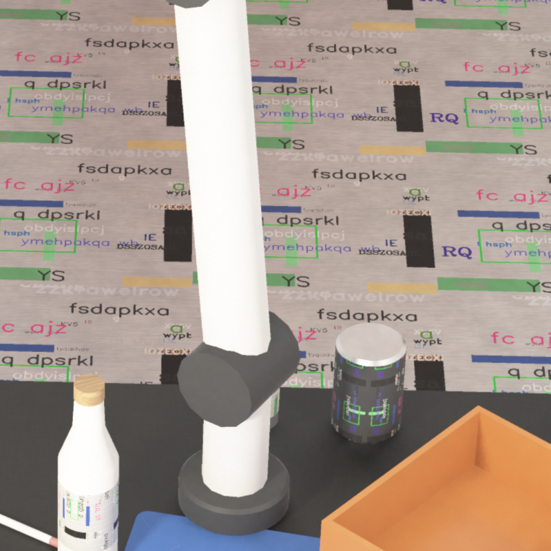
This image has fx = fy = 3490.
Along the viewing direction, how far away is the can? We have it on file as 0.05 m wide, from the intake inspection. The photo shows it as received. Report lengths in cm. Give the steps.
Real span = 5.0 cm (given)
Edge pixels: (333, 380), (403, 385)
Span in the image = sqrt((403 - 333)**2 + (385 - 380)**2) = 70 px
Distance = focal length * real span / span in the image = 3490 * 5.0 / 70 = 249.3 cm
